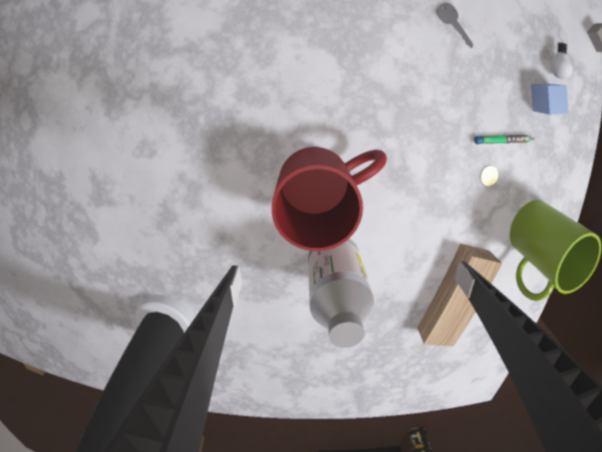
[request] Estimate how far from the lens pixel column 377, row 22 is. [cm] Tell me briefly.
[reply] Roughly 26.1 cm.
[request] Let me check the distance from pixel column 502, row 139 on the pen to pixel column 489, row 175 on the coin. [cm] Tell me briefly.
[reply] Roughly 4.7 cm in a straight line.
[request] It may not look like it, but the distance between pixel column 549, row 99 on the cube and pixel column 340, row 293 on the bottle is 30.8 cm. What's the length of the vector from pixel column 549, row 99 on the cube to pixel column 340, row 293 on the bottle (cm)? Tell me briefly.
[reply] It's 30.8 cm, as stated.
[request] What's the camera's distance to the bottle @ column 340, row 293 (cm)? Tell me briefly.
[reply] It's 26.7 cm away.
